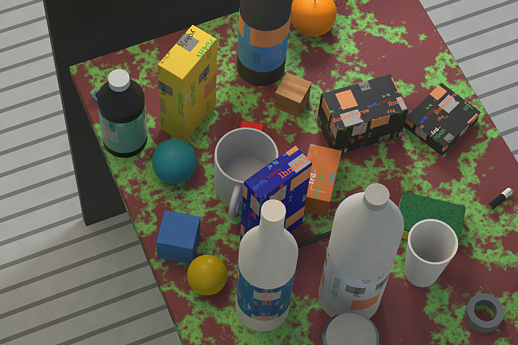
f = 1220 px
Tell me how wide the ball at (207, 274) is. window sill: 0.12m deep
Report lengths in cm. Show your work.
Distance: about 170.1 cm
Edge pixels: (187, 275), (226, 275)
Size in the image = 226 - 187 = 39 px
True size = distance * size in the image / focal length = 170.1 * 39 / 1220 = 5.4 cm
